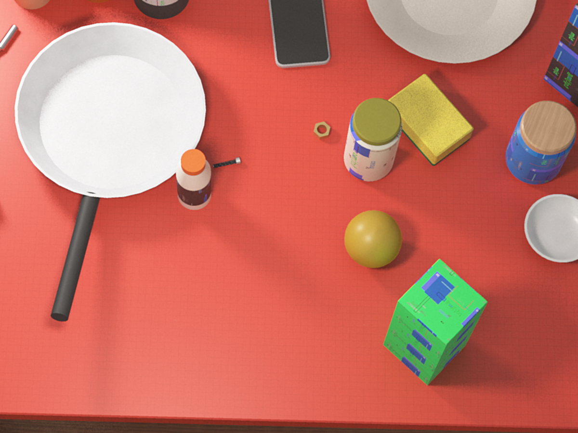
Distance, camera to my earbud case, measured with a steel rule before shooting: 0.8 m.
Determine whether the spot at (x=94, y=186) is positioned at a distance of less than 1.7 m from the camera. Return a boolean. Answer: False
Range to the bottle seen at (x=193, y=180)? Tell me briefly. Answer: Maybe 2.1 m.
